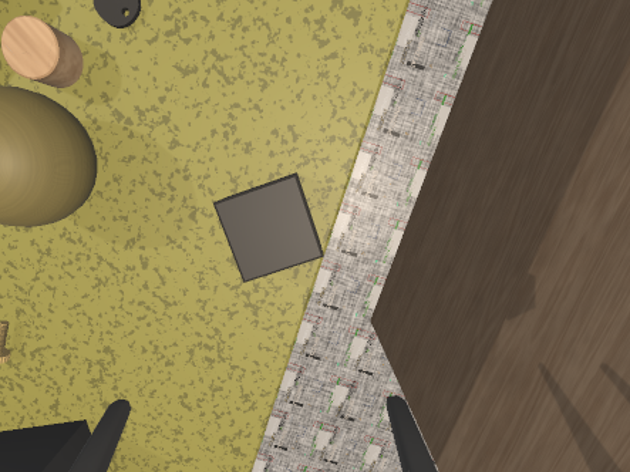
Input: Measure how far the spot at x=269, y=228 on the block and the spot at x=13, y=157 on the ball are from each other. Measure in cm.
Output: Just about 11.2 centimetres.
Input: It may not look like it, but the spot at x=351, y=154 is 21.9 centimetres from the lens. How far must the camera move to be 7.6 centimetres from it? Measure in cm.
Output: Going by the figure you gave, it's 14.3 centimetres.
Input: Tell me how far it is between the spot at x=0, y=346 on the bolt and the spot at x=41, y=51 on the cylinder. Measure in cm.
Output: It comes to 17.8 centimetres.
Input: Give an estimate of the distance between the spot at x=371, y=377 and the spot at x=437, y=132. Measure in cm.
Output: I get 79.8 centimetres.
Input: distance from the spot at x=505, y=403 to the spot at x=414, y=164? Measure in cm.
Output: 75.6 centimetres
